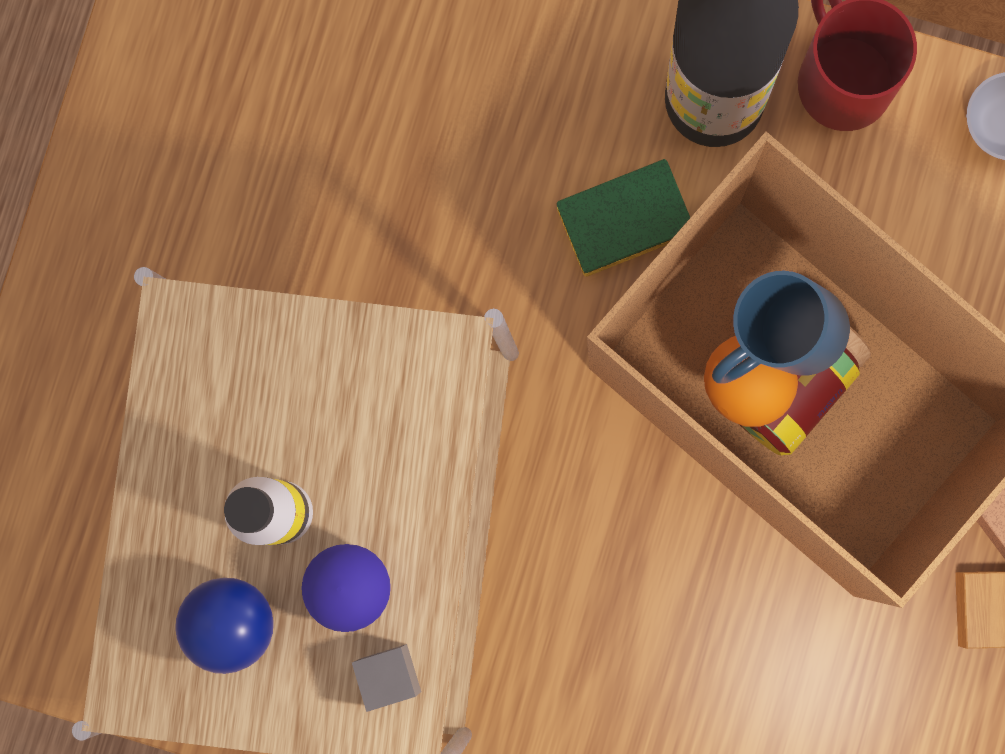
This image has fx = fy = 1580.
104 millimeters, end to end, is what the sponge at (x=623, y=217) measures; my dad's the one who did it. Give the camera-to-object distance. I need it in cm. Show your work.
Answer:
Real size = 10.4 cm (your figure)
Opposite edges: (570, 239), (681, 195)
Size in the image = sqrt((681 - 570)^2 + (239 - 195)^2) = 119 px
Depth = focal length * real size / size in the image = 1580 * 10.4 / 119 = 138.1 cm
